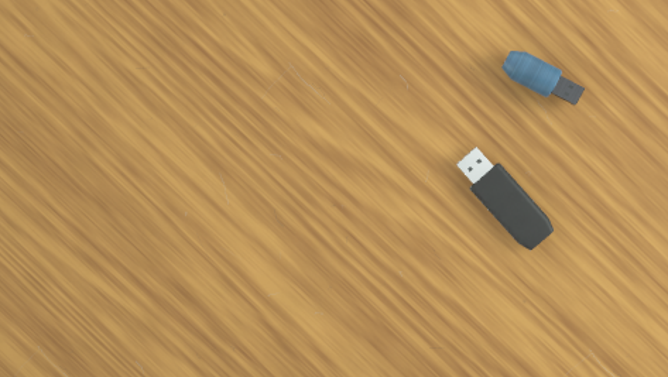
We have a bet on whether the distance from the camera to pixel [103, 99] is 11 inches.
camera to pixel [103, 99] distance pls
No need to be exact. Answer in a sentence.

Pixel [103, 99] sits 12 inches from the camera.

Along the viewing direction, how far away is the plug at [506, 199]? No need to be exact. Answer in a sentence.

The range from the camera to the plug at [506, 199] is 10 inches.

